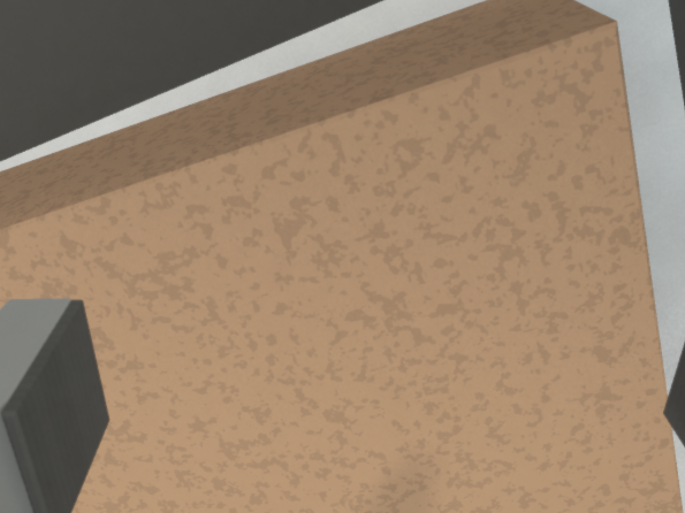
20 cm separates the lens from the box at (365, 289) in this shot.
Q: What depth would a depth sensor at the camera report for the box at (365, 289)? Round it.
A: 20 cm.
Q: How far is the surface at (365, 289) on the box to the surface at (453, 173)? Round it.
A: 4 cm.
